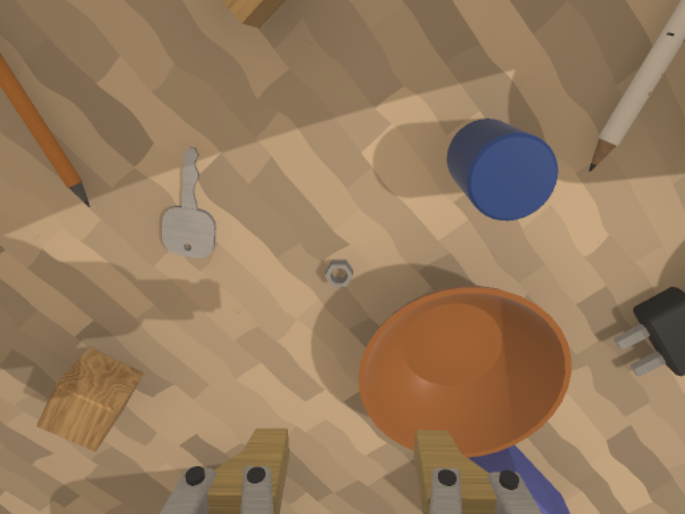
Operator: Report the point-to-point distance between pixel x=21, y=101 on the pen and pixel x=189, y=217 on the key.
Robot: About 87 mm apart.
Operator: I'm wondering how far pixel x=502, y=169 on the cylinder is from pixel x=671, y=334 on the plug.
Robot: Roughly 144 mm.
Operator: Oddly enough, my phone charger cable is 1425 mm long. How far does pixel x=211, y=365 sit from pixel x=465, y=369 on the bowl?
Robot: Close to 148 mm.
